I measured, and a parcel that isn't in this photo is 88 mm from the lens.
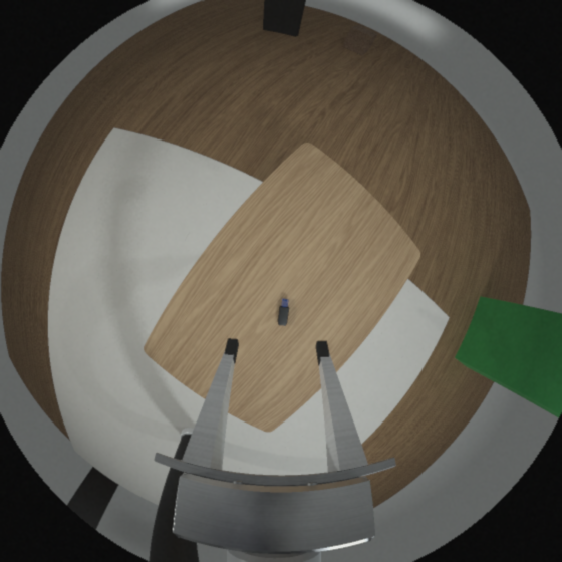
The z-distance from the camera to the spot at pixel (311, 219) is 363 mm.
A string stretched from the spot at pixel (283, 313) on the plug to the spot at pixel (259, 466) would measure 544 mm.
